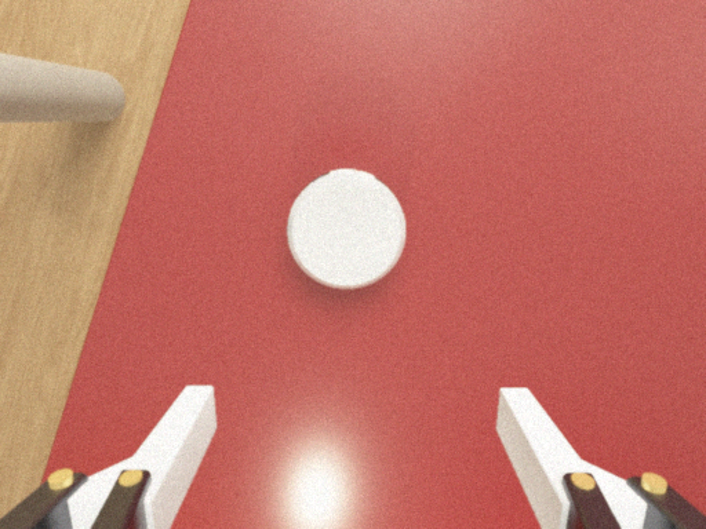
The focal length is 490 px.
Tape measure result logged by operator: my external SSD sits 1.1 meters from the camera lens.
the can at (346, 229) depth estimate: 0.35 meters.
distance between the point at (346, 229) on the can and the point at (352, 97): 0.1 meters.
